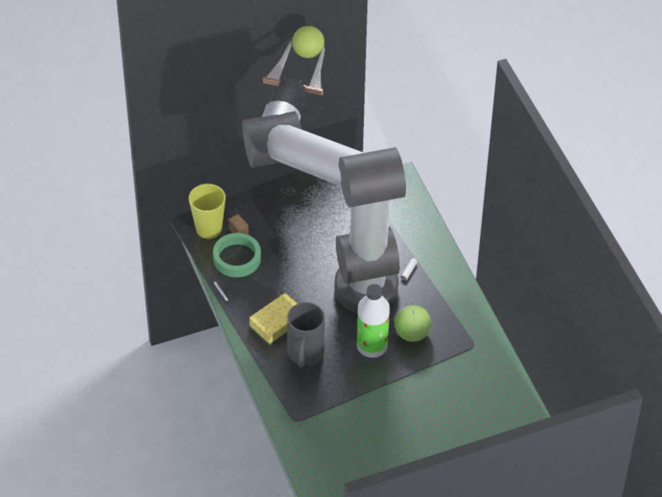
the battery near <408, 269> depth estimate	4.3 m.
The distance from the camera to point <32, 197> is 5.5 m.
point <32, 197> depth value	5.5 m.
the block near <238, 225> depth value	4.4 m.
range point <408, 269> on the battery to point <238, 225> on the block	0.4 m.
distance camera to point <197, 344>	5.2 m.
